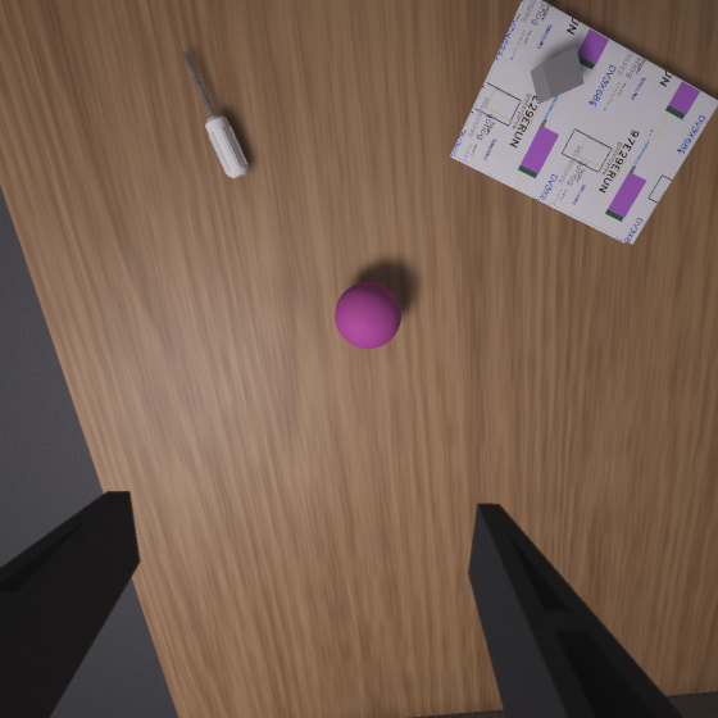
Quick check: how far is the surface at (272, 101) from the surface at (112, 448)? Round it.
~36 cm
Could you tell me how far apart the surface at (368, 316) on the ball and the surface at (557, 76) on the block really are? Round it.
~22 cm
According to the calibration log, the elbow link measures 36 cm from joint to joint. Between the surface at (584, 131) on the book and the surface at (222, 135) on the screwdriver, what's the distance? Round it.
~28 cm
